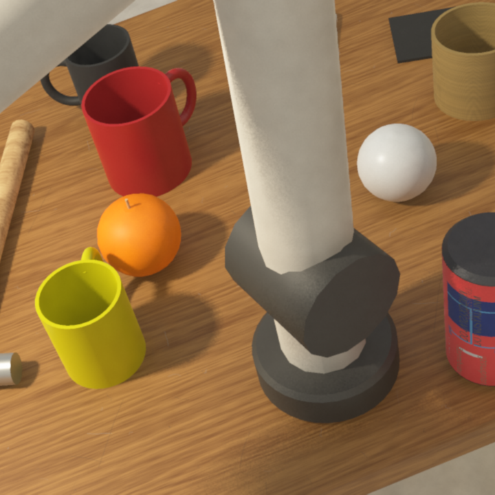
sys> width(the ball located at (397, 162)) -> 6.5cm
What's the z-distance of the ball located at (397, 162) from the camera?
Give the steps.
Actual span ≈ 6.5 cm (your figure)
Edges: (357, 162), (436, 162)
Apparent span = 436 - 357 = 79 px
Focal length ≈ 990 px
Distance = focal length × actual span / apparent span = 990 × 6.5 / 79 = 81.5 cm
